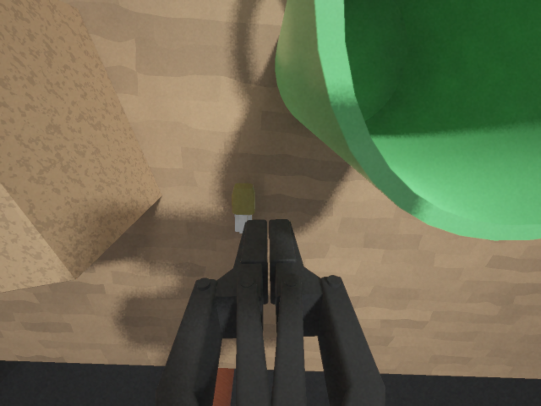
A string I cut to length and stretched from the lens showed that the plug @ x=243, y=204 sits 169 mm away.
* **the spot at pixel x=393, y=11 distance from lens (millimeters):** 128
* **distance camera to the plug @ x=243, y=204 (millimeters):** 169
